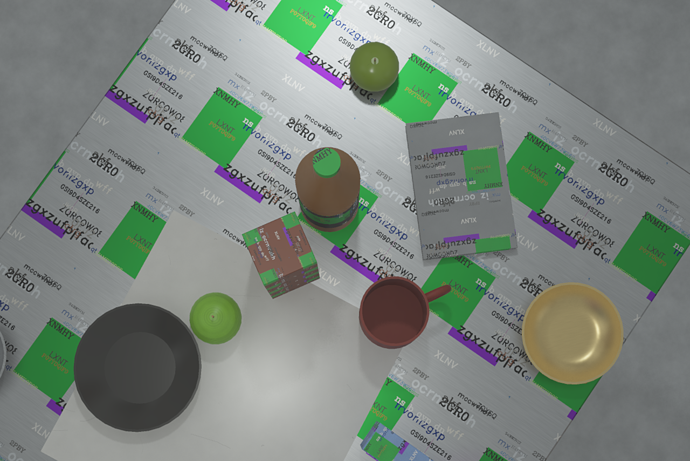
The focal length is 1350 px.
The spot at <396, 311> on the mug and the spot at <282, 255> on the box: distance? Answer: 0.8 feet
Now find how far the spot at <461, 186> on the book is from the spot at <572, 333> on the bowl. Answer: 0.8 feet
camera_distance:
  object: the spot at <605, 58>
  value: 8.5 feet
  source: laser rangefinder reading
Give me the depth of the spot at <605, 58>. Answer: 8.5 feet
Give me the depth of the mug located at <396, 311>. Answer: 5.6 feet
